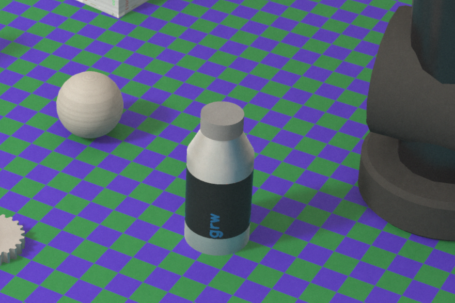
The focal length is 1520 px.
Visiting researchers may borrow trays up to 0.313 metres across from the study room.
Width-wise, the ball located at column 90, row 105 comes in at 0.052 metres.
